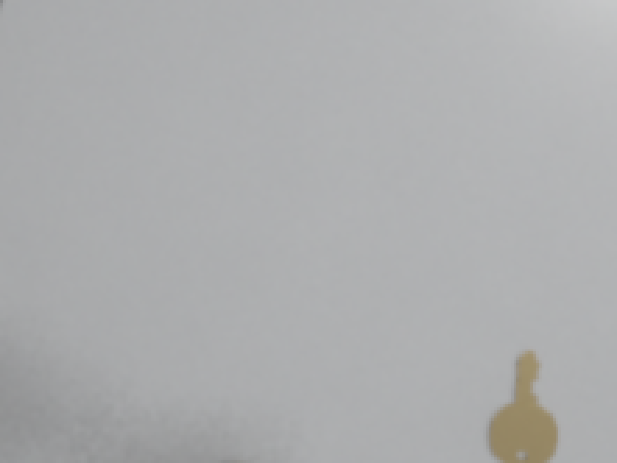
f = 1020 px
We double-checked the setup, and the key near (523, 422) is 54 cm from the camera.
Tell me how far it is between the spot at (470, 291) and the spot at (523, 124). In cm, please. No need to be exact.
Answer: Straight line: 9 cm.
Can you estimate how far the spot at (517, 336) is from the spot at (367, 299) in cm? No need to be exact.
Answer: 8 cm
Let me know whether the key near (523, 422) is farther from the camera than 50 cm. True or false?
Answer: True
